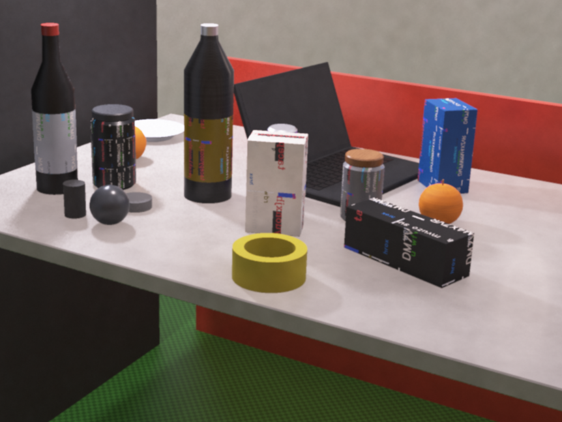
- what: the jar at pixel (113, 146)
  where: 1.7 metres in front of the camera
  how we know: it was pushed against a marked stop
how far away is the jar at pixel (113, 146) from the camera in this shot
1.7 metres.
